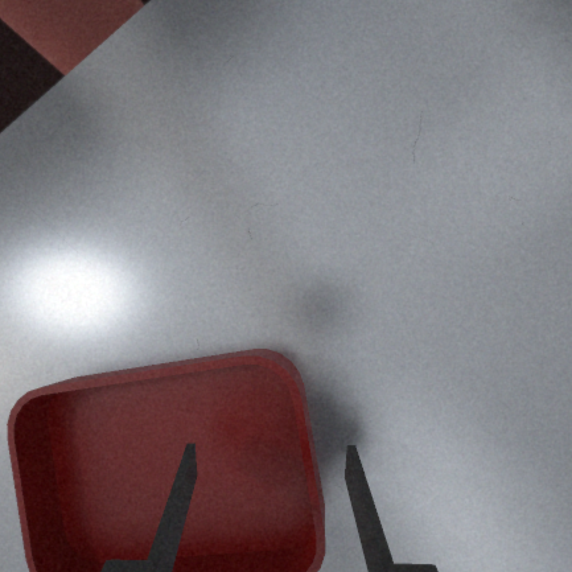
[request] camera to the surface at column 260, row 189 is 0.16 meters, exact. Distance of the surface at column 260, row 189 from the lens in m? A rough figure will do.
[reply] The camera is 0.16 meters from the surface at column 260, row 189.
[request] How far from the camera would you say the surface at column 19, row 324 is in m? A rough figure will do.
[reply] It's 0.17 meters away.
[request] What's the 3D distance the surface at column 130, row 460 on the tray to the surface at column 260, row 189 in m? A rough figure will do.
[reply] Straight line: 0.14 meters.
